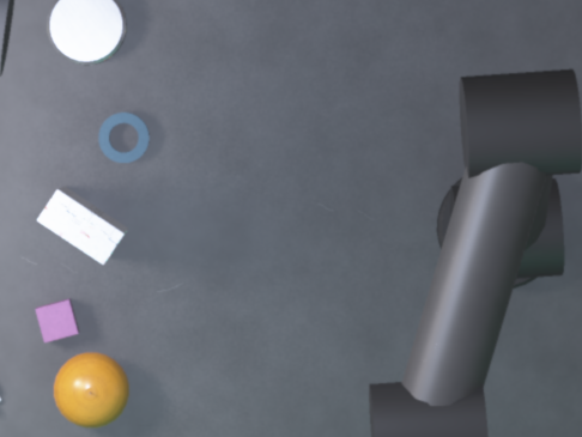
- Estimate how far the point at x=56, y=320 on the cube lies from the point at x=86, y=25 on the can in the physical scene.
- Approx. 0.32 m.
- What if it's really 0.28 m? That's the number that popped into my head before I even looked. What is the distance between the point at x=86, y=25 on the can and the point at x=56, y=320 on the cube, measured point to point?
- Approx. 0.32 m.
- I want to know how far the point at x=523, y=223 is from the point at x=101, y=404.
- Approx. 0.58 m.
